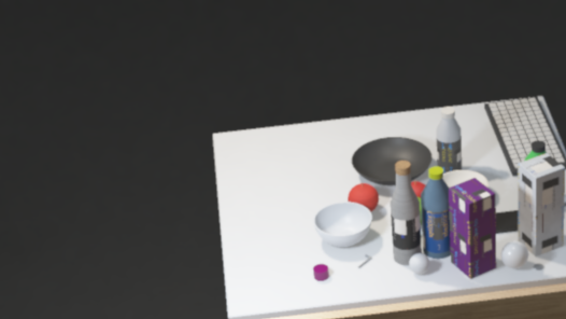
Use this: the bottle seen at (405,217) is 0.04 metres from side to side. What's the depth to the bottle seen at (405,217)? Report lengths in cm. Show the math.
Physical size = 4.0 cm (given)
Opposite edges: (390, 213), (418, 212)
Apparent size = √((418 − 390)² + (213 − 212)²) = 28 px
Focal length ≈ 1600 px
Distance from the camera = focal length × physical size ÷ apparent size = 1600 × 4.0 ÷ 28 = 228.6 cm
